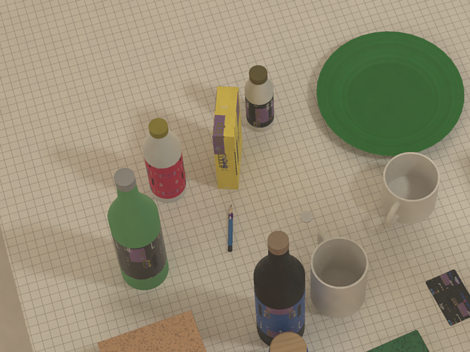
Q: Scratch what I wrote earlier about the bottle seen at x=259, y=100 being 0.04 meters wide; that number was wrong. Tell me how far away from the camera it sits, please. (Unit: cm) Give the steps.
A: True size ≈ 4.6 cm
Opposite edges: (245, 99), (273, 98)
Apparent size = √((273 − 245)² + (99 − 98)²) = 28 px
Focal length ≈ 1410 px
Depth = focal length × true size ÷ apparent size = 1410 × 4.6 ÷ 28 = 231.6 cm
